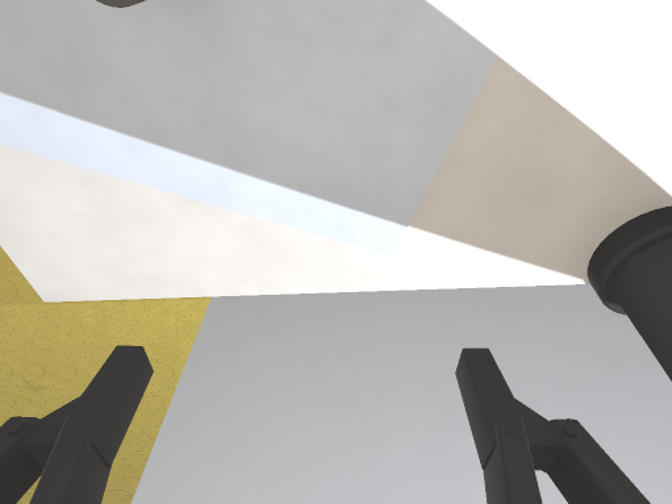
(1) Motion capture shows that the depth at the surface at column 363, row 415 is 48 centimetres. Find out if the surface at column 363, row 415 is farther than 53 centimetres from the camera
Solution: No
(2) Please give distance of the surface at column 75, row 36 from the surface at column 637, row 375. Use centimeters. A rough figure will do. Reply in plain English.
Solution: Straight line: 63 centimetres.
